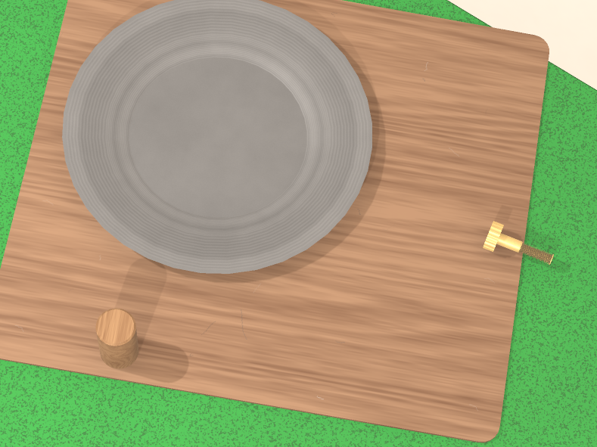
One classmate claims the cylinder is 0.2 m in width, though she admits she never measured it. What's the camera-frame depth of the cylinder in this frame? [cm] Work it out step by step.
Actual size ~ 3.0 cm
Opposite edges: (97, 341), (136, 335)
Size in the image = sqrt((136 - 97)**2 + (341 - 335)**2) = 39 px
Focal length ~ 1760 px
Depth = focal length * actual size / size in the image = 1760 * 3.0 / 39 = 135.4 cm
